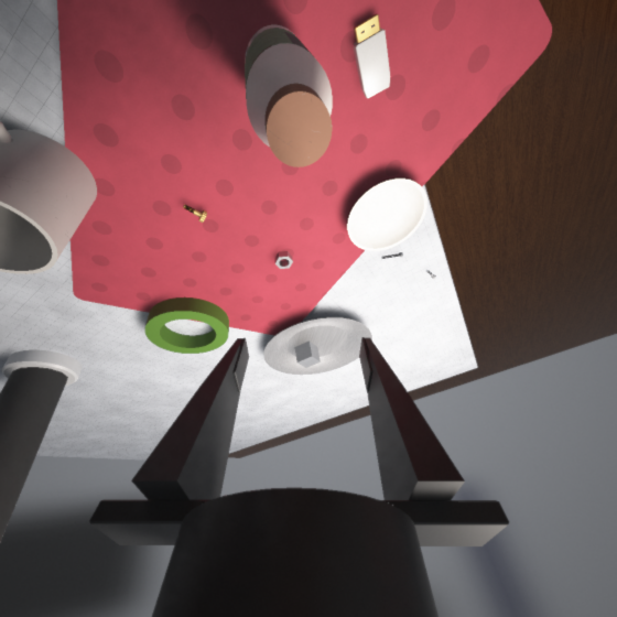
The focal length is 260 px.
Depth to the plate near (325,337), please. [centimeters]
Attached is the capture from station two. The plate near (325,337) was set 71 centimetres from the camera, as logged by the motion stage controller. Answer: The depth is 71 centimeters.
